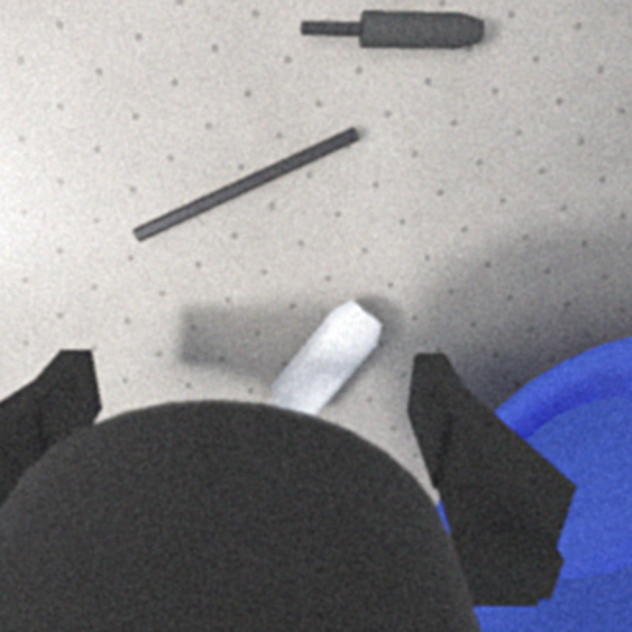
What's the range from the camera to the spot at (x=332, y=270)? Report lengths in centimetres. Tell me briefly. Depth: 16.1 centimetres.
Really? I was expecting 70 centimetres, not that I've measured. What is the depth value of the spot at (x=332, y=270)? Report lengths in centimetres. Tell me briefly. 16.1 centimetres from the camera.
